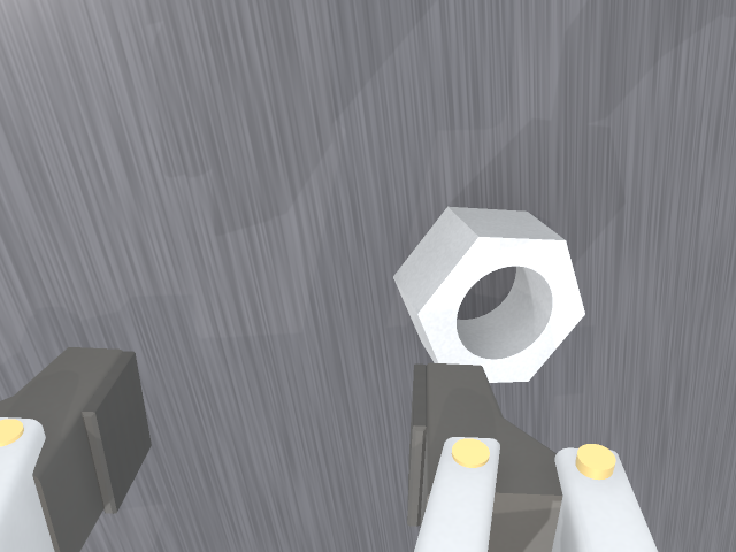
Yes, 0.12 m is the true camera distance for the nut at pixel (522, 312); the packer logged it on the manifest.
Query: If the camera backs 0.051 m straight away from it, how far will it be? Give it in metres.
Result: Going by the figure you gave, it's 0.171 m.
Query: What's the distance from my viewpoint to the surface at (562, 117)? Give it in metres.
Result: The camera is 0.113 m from the surface at (562, 117).
